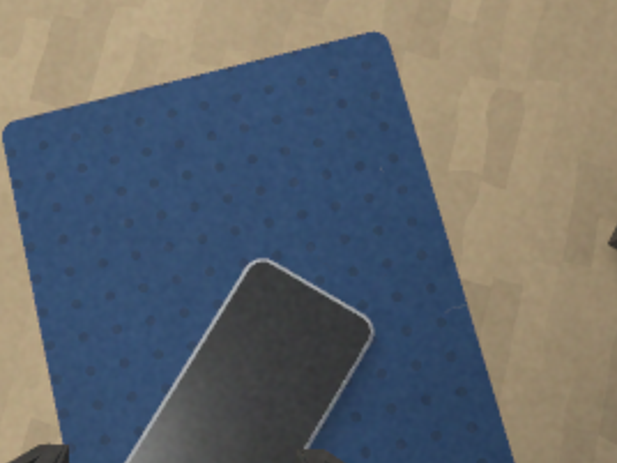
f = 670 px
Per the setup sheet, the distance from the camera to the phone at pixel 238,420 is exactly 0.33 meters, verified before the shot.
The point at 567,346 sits 0.36 meters from the camera.
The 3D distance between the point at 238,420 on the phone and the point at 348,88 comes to 0.19 meters.
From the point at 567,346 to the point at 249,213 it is 0.18 meters.
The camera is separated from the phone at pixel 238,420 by 0.33 meters.
